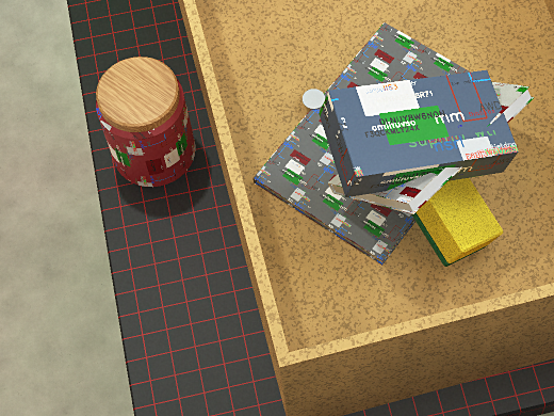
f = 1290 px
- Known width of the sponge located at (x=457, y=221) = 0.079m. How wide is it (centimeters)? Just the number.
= 7.9
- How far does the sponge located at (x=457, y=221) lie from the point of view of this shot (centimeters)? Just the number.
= 141.4
